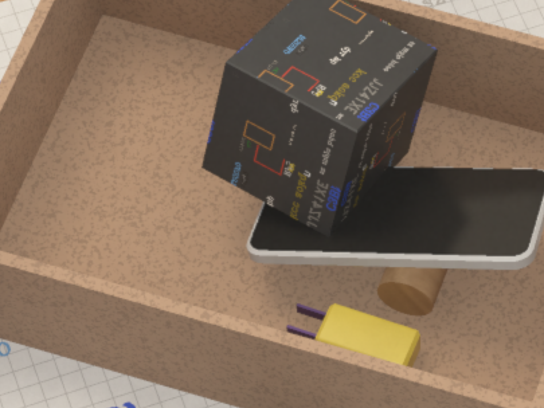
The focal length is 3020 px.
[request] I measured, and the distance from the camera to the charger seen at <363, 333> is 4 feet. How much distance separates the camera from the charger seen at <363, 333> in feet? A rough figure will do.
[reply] The range from the camera to the charger seen at <363, 333> is 4 feet.
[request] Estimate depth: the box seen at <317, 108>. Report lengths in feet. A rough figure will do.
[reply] The range from the camera to the box seen at <317, 108> is 4 feet.
